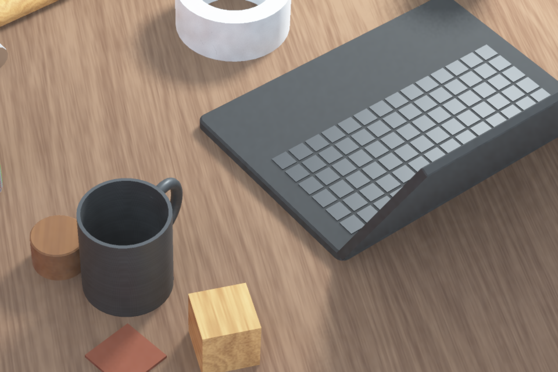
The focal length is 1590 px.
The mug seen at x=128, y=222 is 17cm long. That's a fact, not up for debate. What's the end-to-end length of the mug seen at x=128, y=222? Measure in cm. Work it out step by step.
Physical size ≈ 17.0 cm (given)
No estimate is needed, so the answer is 17.0 cm.
